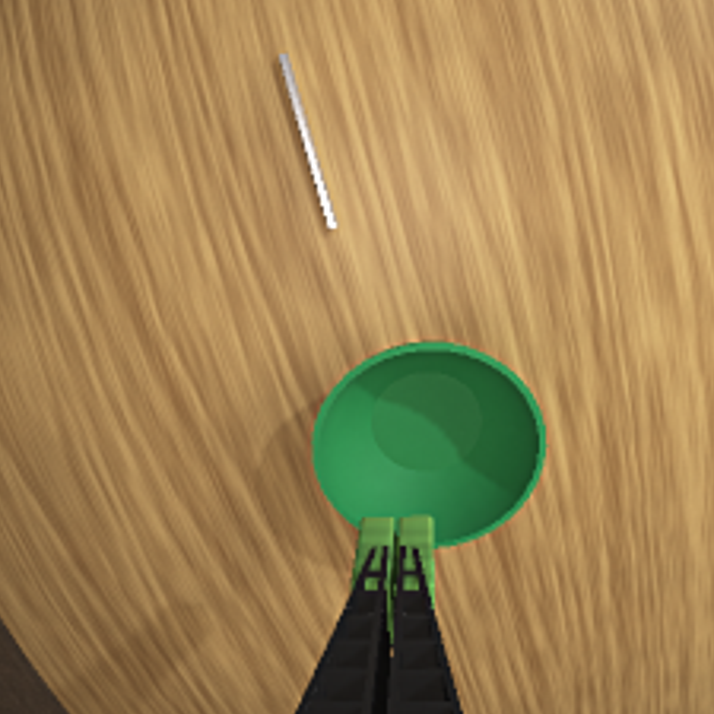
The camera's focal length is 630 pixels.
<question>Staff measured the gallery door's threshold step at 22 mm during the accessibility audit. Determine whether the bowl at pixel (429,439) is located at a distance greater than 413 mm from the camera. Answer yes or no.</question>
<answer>no</answer>
